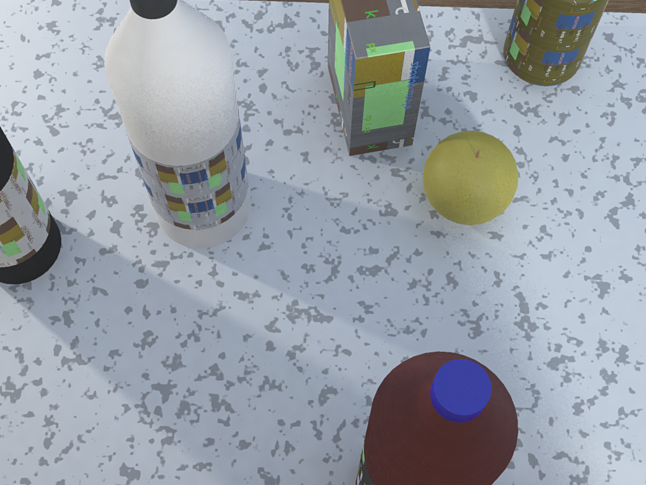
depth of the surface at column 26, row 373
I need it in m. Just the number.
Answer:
0.823
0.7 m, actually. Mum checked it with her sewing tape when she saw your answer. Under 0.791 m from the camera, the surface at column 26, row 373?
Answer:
Yep
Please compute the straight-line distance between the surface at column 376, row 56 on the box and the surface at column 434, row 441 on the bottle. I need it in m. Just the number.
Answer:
0.299
